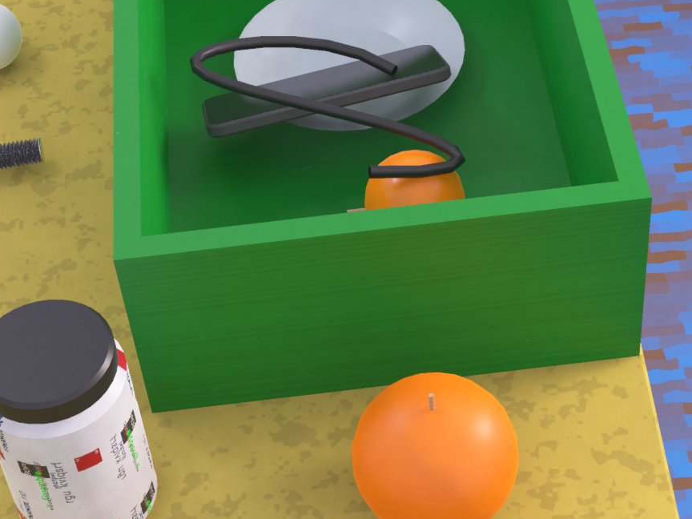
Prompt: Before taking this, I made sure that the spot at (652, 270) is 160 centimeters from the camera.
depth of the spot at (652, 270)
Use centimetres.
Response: 160 centimetres

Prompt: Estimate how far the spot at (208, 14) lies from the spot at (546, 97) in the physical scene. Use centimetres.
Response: 19.2 centimetres

